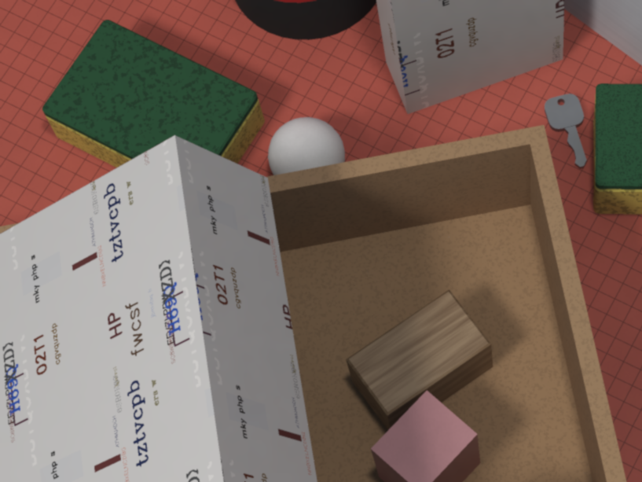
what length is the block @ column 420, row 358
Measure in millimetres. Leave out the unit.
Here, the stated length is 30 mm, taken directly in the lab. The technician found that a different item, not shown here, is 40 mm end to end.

30

